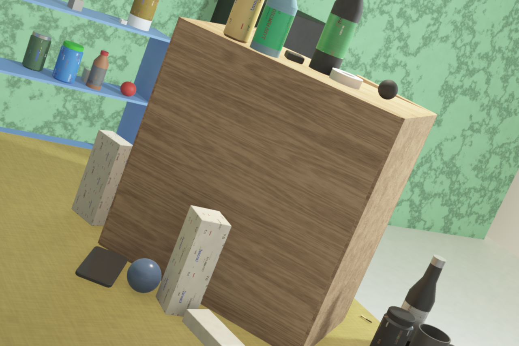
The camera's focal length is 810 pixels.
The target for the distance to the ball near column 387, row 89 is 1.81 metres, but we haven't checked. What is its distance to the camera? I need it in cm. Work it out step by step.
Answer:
Actual size ≈ 3.8 cm
Edges: (378, 89), (397, 89)
Apparent size = 397 - 378 = 19 px
Distance = focal length × actual size / apparent size = 810 × 3.8 / 19 = 162.0 cm
